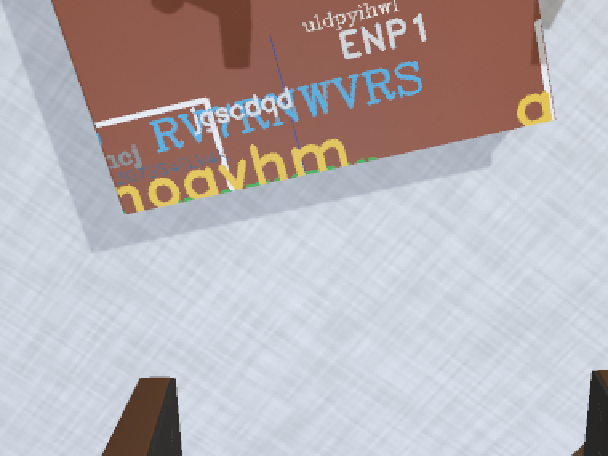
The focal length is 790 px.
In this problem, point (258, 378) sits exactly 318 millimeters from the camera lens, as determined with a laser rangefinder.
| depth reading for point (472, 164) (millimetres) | 280 |
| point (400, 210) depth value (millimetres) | 288 |
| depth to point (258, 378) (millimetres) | 318 |
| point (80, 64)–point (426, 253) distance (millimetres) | 139 |
